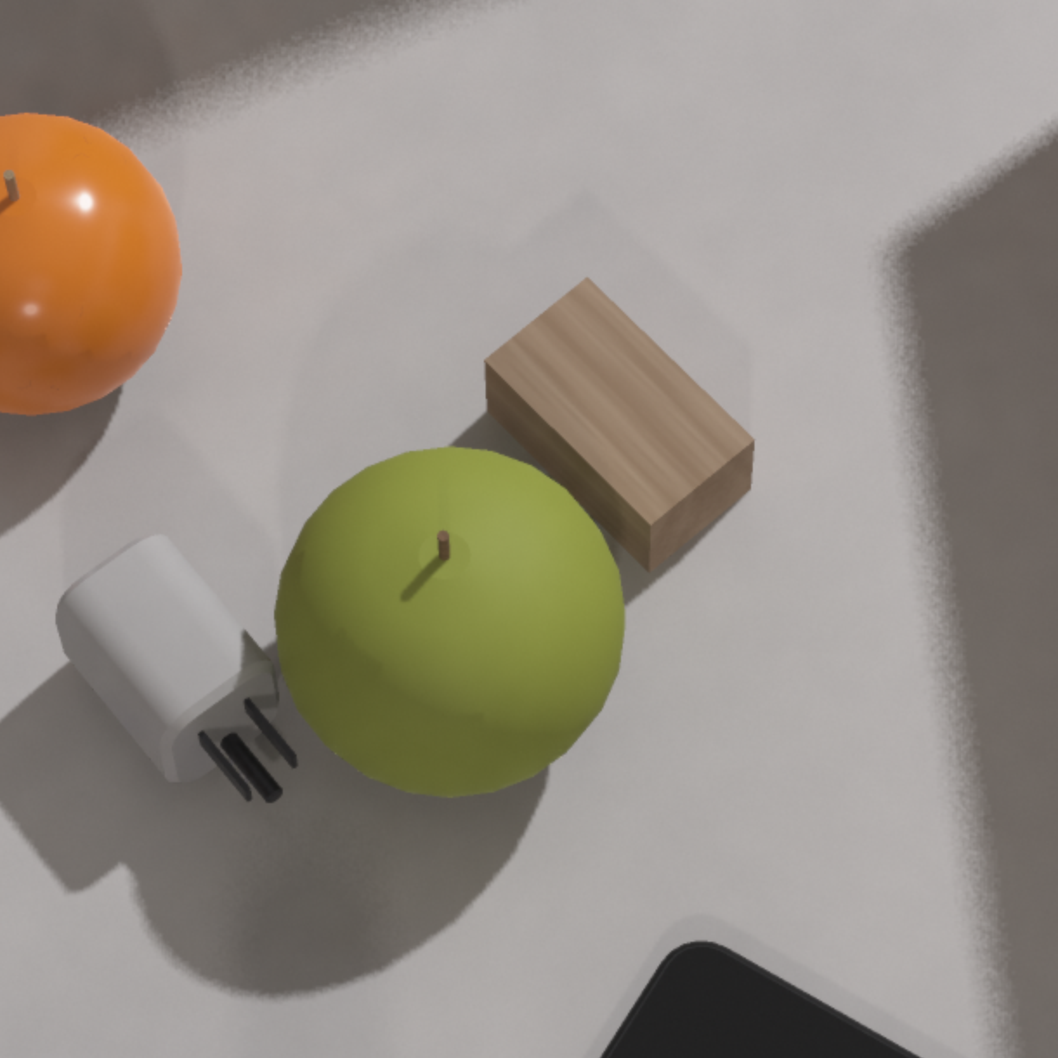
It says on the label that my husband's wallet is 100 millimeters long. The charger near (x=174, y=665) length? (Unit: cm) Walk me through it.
Distance from the camera ≈ 98.0 cm
Edges: (94, 567), (280, 795)
Size in the image = sqrt((280 - 94)^2 + (795 - 567)^2) = 294 px
Focal length ≈ 4380 px
True size = distance from the camera * size in the image / focal length = 98.0 * 294 / 4380 = 6.6 cm
